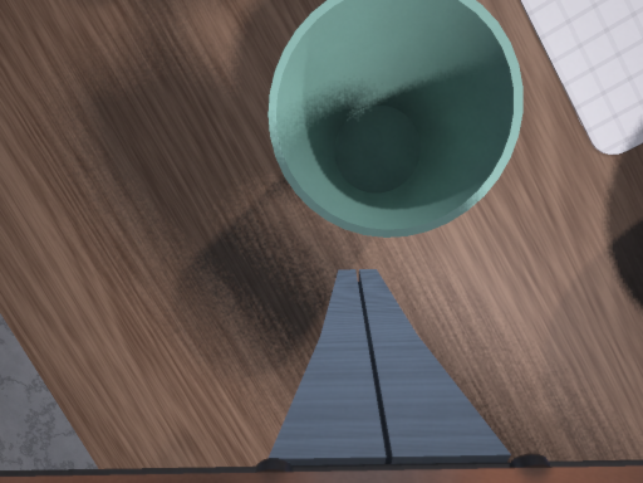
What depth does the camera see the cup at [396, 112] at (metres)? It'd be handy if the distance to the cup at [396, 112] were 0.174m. 0.224m
